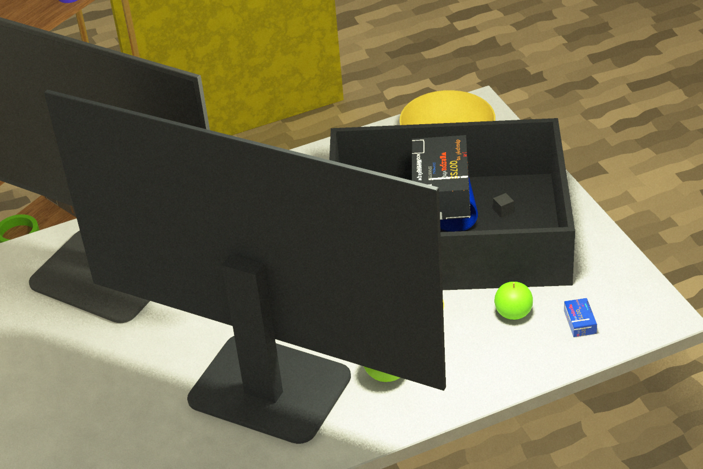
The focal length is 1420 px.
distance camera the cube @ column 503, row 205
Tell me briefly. Its depth is about 8.1 feet.
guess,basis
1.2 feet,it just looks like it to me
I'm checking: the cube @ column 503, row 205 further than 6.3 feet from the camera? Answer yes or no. Yes
